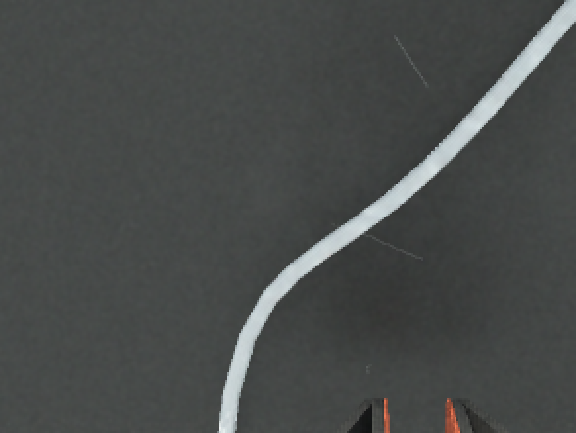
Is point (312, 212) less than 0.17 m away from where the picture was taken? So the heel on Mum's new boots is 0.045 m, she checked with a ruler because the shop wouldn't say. yes
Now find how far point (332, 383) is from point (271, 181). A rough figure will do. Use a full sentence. Taking depth into account, point (271, 181) and point (332, 383) are 0.06 m apart.
